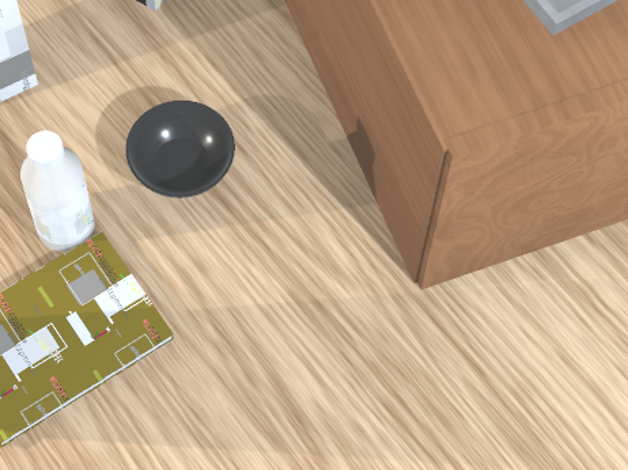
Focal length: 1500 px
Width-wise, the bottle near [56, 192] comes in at 0.05 m.
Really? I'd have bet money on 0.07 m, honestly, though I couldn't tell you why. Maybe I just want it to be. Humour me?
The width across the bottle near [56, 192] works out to 0.05 m.
